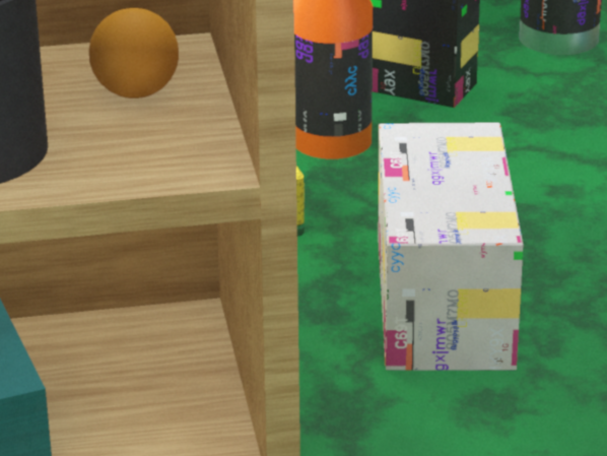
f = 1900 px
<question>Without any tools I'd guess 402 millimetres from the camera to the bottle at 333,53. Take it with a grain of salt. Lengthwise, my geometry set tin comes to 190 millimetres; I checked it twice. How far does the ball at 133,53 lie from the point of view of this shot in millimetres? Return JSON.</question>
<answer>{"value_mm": 817}</answer>
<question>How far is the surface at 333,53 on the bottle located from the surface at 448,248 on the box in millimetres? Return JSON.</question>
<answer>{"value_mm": 233}</answer>
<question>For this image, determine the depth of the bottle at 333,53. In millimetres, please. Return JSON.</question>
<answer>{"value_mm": 1107}</answer>
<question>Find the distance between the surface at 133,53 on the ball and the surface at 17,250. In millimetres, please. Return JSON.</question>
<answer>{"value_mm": 169}</answer>
